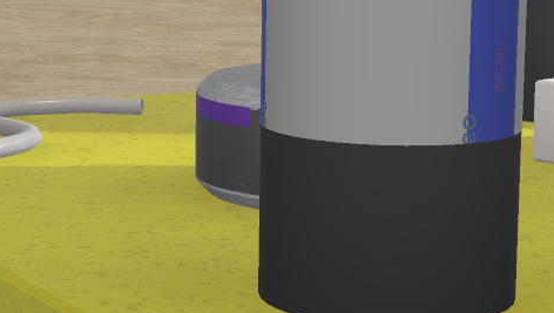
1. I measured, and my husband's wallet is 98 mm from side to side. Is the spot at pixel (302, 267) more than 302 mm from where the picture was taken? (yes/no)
Yes.
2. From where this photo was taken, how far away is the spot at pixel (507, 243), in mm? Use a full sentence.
The depth of the spot at pixel (507, 243) is 386 mm.
